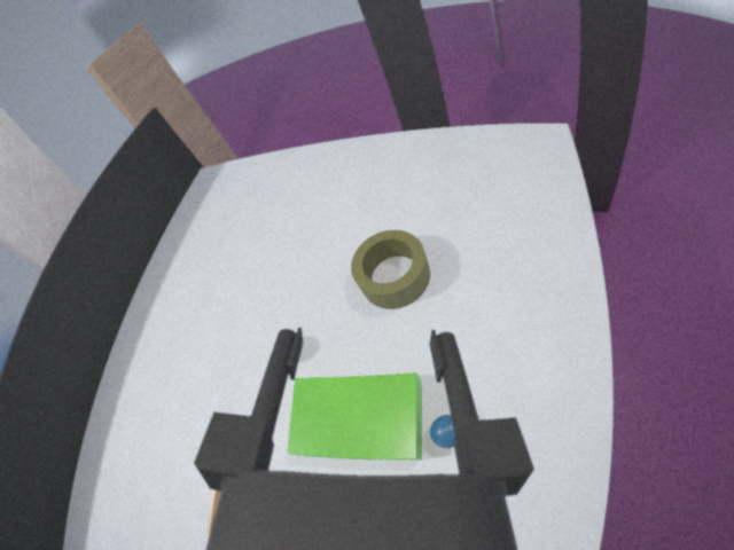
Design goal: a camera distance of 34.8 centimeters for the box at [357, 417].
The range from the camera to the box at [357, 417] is 41.7 centimeters.
